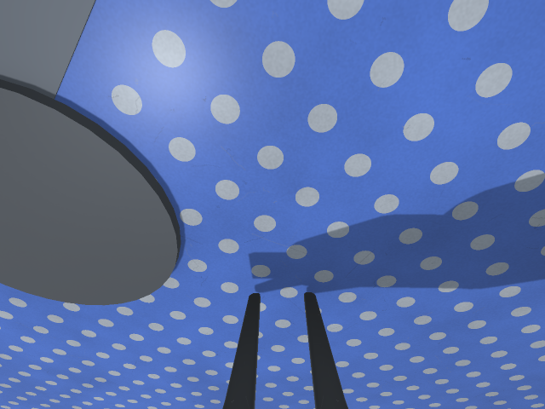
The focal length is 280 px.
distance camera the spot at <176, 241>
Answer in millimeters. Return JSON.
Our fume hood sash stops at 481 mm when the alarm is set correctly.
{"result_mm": 95}

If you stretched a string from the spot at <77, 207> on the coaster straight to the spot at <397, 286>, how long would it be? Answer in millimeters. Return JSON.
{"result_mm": 119}

